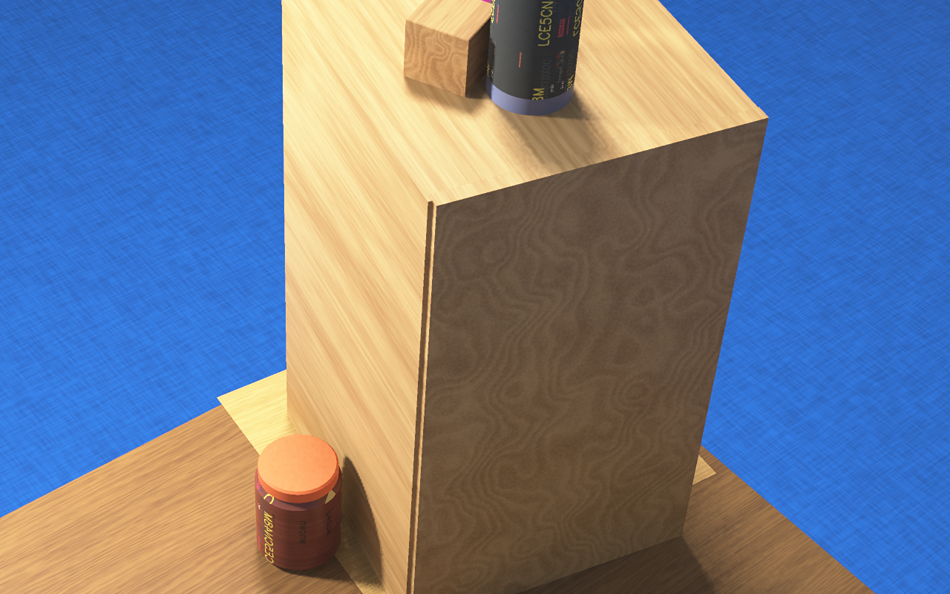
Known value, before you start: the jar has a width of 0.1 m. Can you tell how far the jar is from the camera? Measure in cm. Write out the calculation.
Physical span = 10.0 cm (from the question)
Edges: (255, 502), (341, 502)
Span in the image = 341 − 255 = 86 px
Focal length ≈ 1890 px
Distance from the camera = focal length × physical span ÷ span in the image = 1890 × 10.0 ÷ 86 = 219.8 cm
